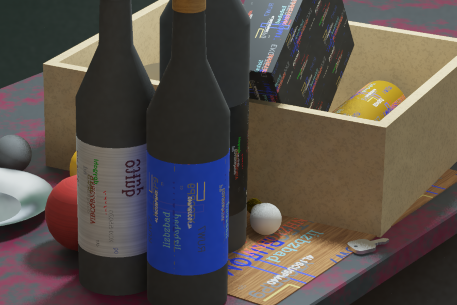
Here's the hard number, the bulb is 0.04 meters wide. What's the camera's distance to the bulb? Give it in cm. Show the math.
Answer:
Real size ~ 4.0 cm, as given
Opposite edges: (249, 212), (280, 224)
Apparent size = sqrt((280 - 249)**2 + (224 - 212)**2) = 33 px
Focal length ~ 1770 px
Distance = focal length * real size / apparent size = 1770 * 4.0 / 33 = 214.5 cm
